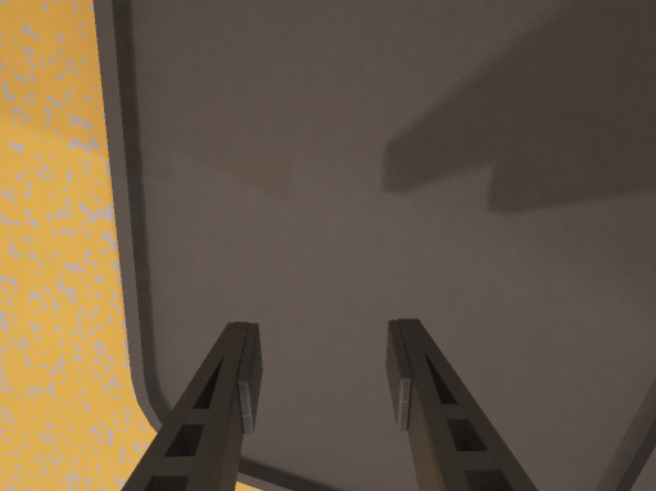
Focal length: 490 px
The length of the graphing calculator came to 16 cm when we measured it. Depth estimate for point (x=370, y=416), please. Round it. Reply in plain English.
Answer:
Seen from the camera, point (x=370, y=416) lies at a depth of 20 cm.
